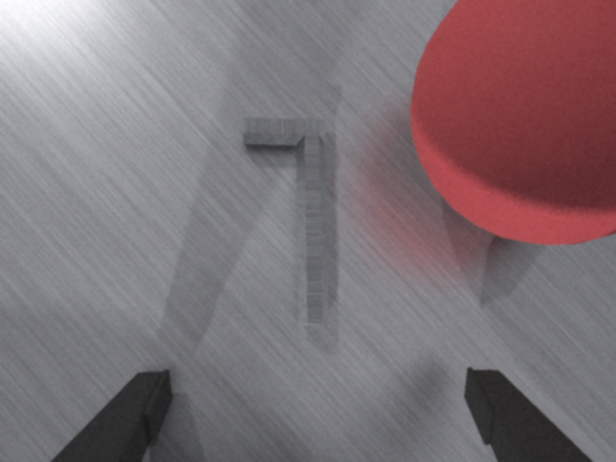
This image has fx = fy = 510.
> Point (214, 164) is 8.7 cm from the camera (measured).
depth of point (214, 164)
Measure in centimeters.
8.7 cm
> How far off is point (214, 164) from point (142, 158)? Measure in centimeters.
1.2 cm
